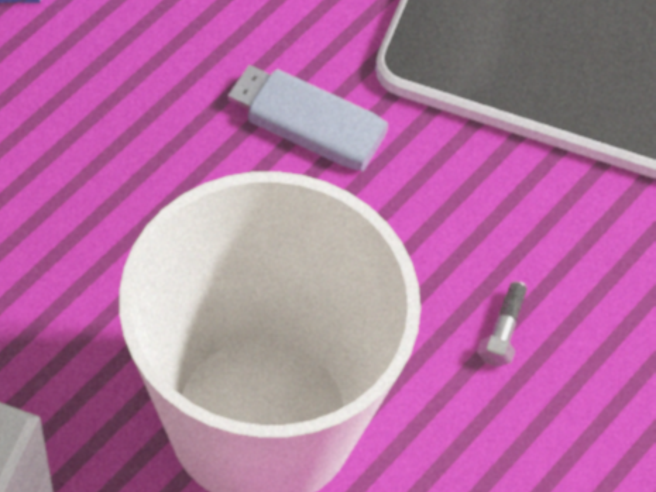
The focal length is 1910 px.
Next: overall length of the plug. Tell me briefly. I'd say 5.1 centimetres.
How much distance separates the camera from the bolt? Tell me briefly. The bolt sits about 58.4 centimetres away.
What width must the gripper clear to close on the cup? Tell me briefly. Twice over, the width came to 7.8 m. 7.8 m can't be right. It looks like about 7.8 centimetres.
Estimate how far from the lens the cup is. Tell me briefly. Around 58.2 centimetres.
